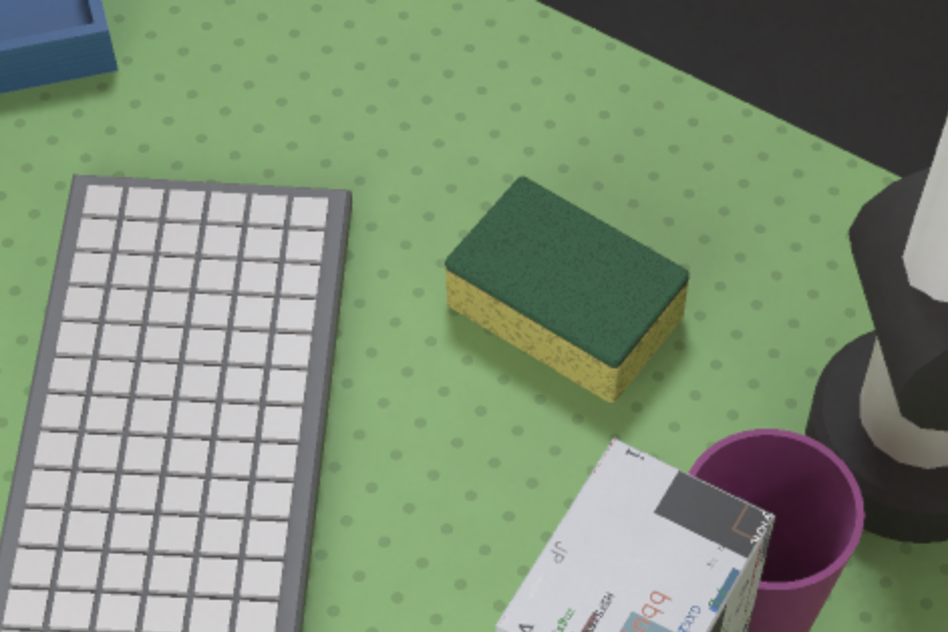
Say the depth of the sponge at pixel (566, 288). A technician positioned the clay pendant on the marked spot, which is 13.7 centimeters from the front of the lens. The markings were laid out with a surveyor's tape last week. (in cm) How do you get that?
Actual size: about 6.9 cm
Endpoints: (527, 350), (604, 221)
Size in the image = sqrt((604 - 527)^2 + (350 - 221)^2) = 150 px
Focal length: about 2110 px
Distance = focal length * actual size / size in the image = 2110 * 6.9 / 150 = 97.1 cm
